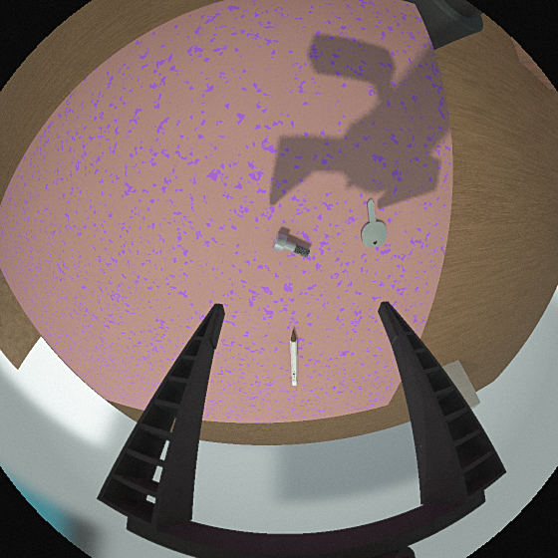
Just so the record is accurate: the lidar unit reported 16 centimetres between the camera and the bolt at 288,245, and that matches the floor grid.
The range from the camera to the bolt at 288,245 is 16 centimetres.
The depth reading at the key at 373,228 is 16 centimetres.
